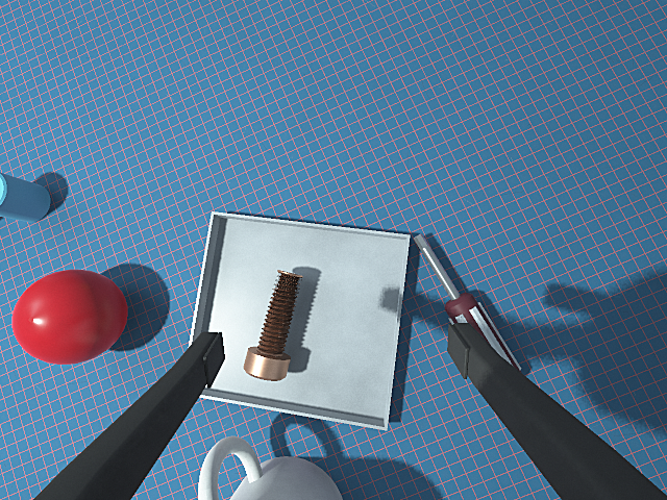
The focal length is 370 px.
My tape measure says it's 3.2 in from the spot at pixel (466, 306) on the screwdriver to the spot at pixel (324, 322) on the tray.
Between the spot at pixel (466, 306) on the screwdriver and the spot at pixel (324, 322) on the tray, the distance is 3.2 in.
